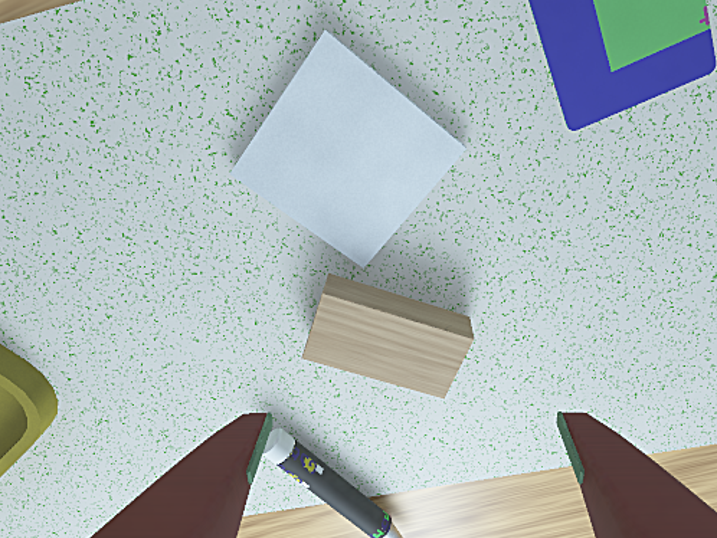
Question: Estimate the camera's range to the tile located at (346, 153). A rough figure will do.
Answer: About 7 inches.

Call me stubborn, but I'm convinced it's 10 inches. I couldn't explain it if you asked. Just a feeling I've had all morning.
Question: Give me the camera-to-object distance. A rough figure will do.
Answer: Estimated at 7 inches.

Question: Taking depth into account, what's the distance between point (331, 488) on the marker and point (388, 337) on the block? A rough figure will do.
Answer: About 4 inches.

